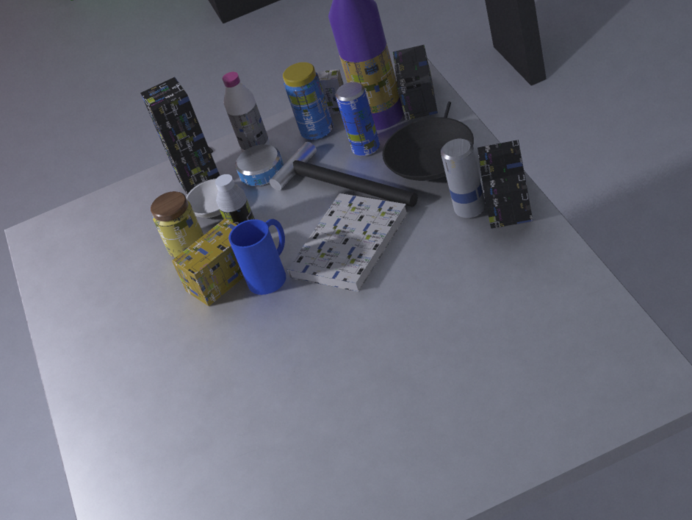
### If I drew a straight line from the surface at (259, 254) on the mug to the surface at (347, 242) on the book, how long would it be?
About 0.5 feet

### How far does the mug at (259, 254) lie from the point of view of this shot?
About 6.4 feet

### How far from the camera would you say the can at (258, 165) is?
About 7.2 feet

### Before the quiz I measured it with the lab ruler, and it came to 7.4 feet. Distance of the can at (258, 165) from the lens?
7.4 feet

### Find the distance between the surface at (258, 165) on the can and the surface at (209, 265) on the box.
About 1 foot

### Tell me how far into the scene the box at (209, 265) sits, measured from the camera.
About 6.7 feet

